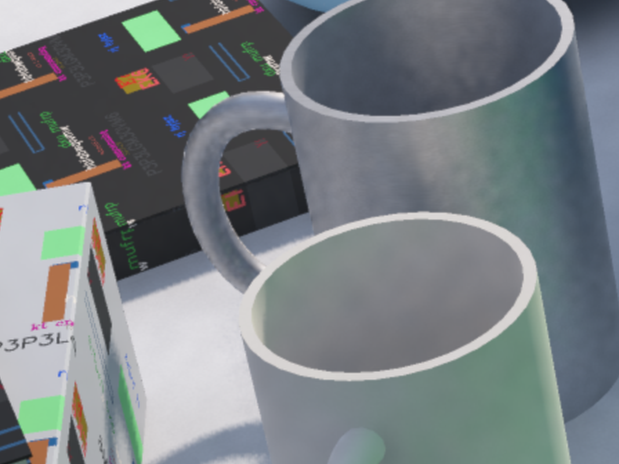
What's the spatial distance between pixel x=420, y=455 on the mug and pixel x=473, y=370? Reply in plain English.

approx 2.3 centimeters

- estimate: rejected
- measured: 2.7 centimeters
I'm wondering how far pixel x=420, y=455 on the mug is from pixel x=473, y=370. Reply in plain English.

I get 2.7 centimeters.

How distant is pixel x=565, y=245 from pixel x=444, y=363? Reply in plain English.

Straight line: 14.2 centimeters.

